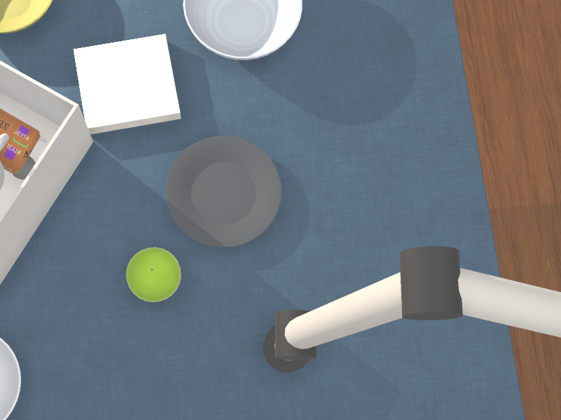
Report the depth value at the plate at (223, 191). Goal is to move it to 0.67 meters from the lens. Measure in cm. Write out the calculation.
Physical size ≈ 18.2 cm
Edges: (166, 191), (281, 191)
Size in pixels = 281 - 166 = 115 px
Focal length ≈ 940 px
Distance = focal length * physical size / size in pixels = 940 * 18.2 / 115 = 148.8 cm
